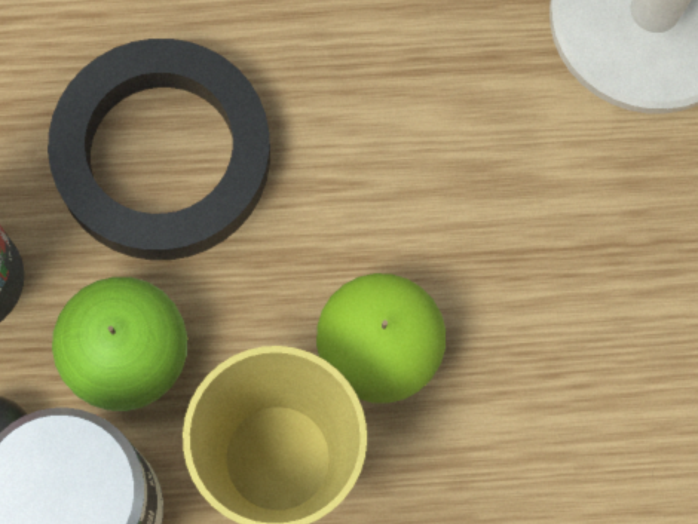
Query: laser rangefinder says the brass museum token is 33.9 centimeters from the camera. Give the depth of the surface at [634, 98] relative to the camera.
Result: 82.4 centimeters
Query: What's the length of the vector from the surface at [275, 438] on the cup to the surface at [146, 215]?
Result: 13 centimeters
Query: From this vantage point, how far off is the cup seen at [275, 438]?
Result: 78.8 centimeters
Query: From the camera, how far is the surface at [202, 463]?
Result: 71.8 centimeters
